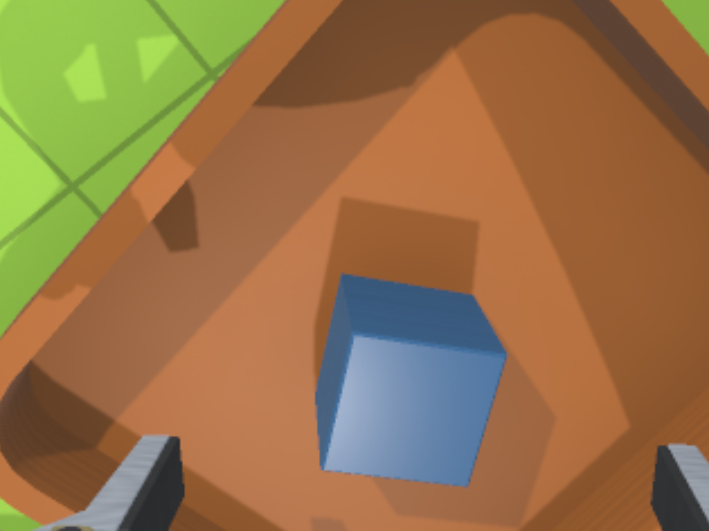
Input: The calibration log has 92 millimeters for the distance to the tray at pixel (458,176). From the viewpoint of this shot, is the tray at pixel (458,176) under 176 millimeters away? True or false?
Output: True
